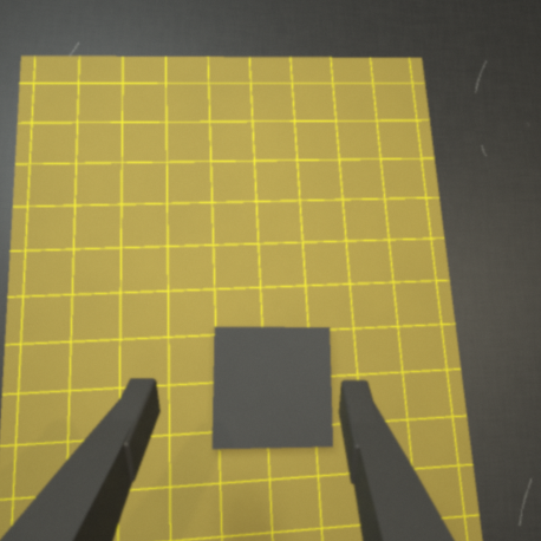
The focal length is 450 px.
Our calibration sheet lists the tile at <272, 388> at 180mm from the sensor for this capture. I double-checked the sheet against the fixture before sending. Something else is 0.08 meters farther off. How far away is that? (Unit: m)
It works out to 0.26 meters.

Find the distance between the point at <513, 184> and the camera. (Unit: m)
Depth: 0.213 meters.

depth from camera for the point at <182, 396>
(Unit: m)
It's 0.181 meters away.

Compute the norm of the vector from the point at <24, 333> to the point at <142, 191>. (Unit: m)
0.077 meters

